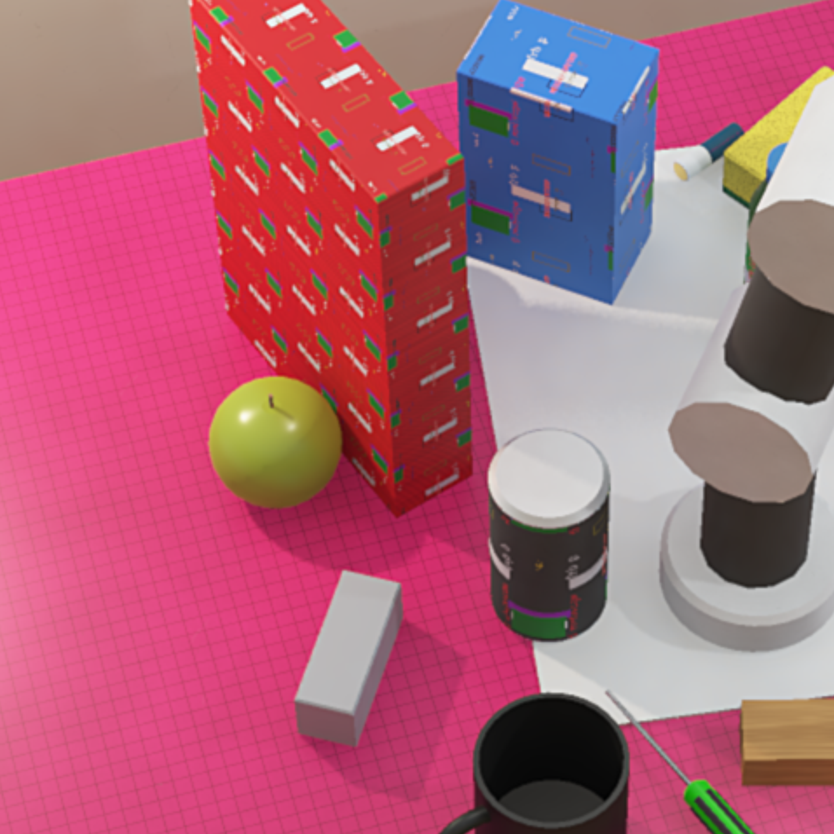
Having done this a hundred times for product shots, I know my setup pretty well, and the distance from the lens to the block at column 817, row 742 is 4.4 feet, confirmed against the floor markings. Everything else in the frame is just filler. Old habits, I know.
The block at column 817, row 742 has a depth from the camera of 4.4 feet.
